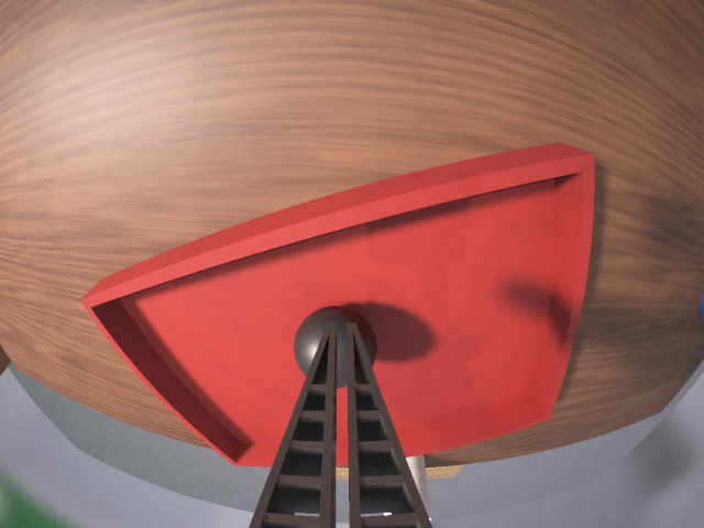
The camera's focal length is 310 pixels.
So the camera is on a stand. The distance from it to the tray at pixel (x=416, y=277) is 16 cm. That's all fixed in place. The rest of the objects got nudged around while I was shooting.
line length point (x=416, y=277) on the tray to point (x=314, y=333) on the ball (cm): 6
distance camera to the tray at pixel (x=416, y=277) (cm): 16
